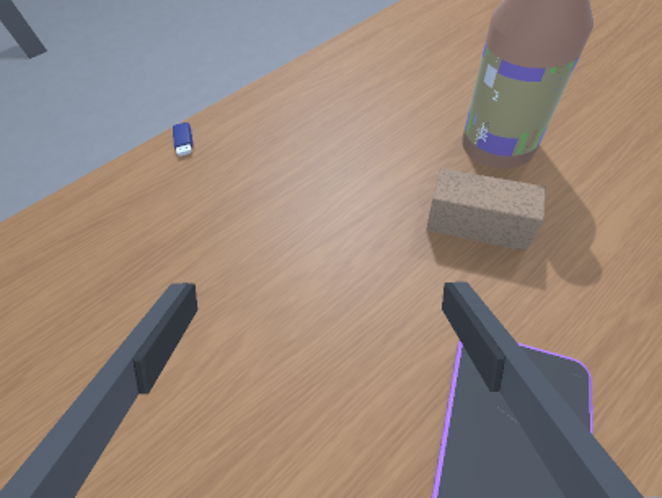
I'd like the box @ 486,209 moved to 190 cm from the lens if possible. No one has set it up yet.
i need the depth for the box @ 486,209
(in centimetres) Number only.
27.3
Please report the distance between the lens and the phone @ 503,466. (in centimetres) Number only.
21.9
